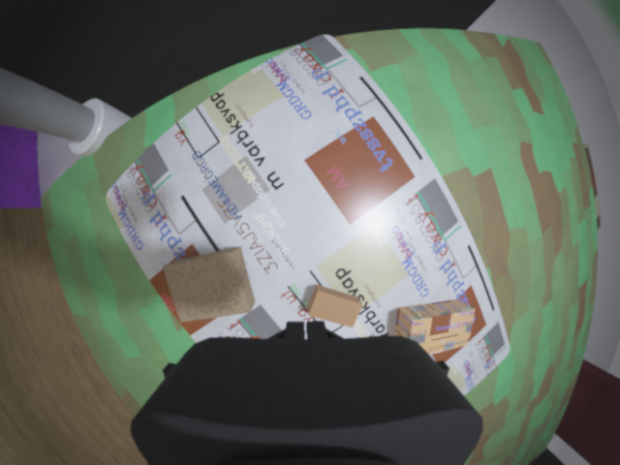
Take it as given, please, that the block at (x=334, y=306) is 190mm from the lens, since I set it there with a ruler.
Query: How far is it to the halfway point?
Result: 95mm
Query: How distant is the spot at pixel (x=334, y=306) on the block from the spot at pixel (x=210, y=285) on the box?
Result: 101mm
